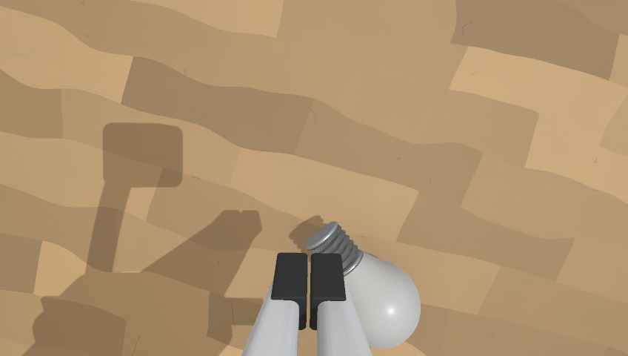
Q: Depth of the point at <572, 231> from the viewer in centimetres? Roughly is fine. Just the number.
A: 22
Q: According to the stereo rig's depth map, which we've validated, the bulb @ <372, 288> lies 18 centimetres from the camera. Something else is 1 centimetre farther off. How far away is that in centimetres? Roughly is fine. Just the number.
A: 19
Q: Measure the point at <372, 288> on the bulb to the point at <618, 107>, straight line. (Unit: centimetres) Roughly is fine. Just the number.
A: 22
